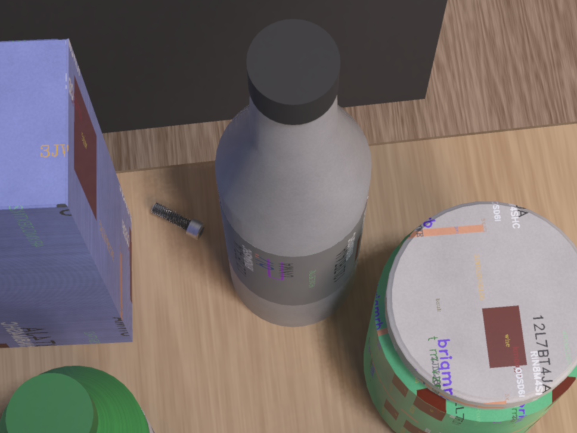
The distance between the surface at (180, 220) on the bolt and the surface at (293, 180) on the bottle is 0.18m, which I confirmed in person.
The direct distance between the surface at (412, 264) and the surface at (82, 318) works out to 0.16m.
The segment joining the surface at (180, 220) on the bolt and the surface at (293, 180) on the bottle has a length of 0.18m.
